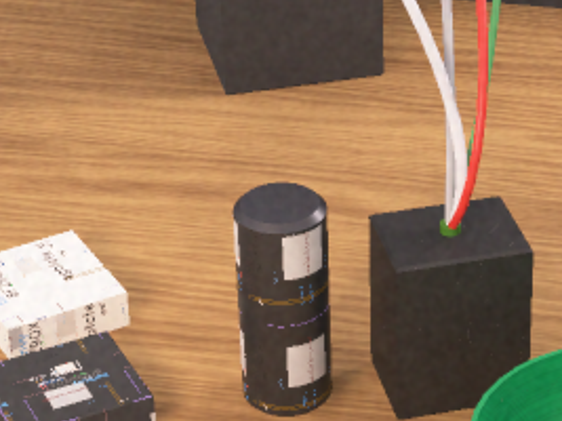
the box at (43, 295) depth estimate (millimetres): 1282
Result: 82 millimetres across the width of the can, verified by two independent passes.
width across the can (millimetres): 82
